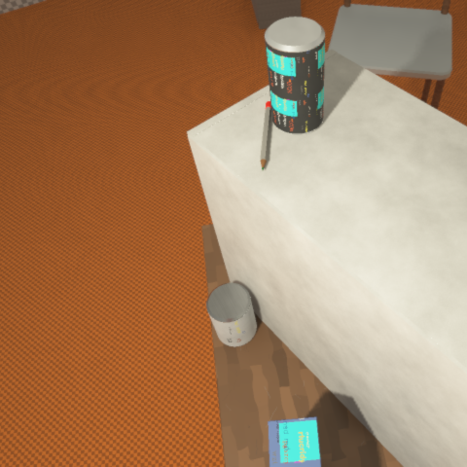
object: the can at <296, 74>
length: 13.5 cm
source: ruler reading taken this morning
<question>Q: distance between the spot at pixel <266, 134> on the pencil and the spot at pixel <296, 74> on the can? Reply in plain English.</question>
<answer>It comes to 9.5 cm.</answer>
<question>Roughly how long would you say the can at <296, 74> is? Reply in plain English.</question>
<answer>It's 13.5 cm, as stated.</answer>
